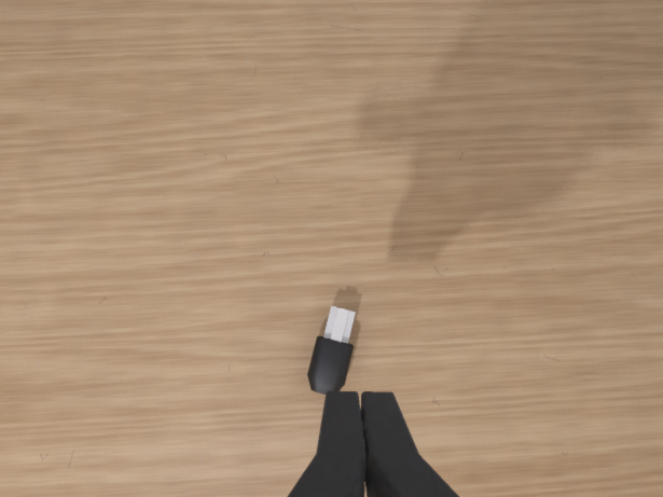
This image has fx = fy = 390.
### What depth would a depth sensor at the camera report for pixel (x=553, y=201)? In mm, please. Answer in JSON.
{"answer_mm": 203}

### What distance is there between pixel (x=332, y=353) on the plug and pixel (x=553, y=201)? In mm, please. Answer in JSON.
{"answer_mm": 138}

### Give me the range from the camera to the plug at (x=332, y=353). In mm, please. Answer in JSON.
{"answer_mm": 175}

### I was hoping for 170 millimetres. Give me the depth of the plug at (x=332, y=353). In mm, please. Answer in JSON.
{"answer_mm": 175}

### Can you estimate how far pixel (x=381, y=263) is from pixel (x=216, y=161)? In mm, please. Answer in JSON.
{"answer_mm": 100}

